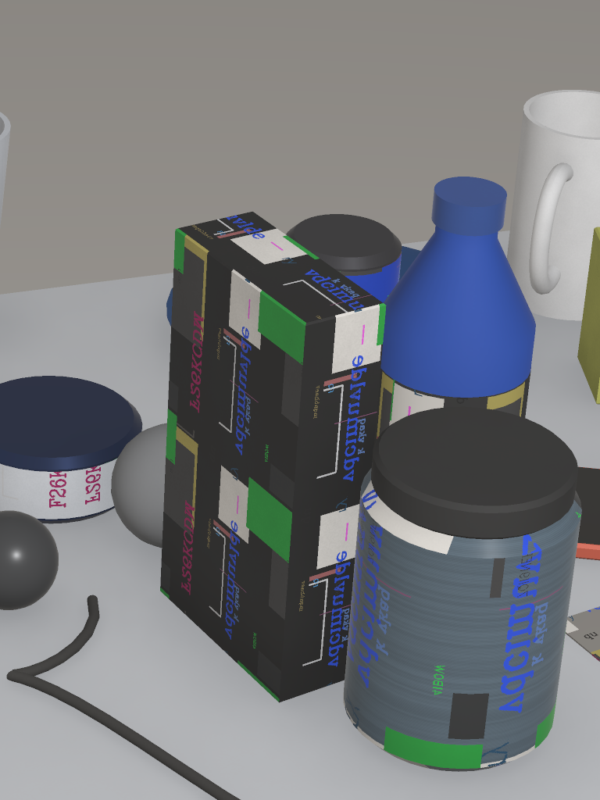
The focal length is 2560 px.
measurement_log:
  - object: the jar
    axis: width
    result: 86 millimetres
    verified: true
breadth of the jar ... 86 millimetres.
